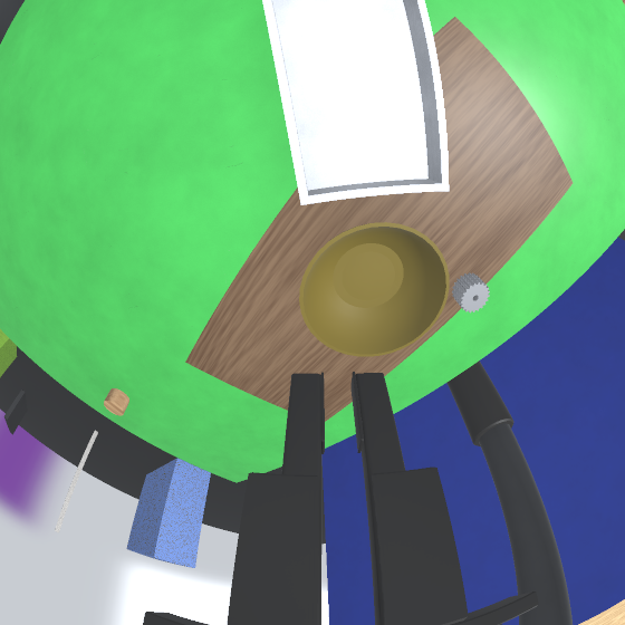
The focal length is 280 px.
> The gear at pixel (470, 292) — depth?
236 millimetres
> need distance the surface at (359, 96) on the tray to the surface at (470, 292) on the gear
197 millimetres
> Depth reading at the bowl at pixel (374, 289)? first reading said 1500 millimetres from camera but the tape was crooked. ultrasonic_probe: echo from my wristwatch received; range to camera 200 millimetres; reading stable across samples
252 millimetres
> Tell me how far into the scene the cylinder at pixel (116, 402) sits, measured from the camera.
326 millimetres
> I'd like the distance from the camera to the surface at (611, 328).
357 millimetres
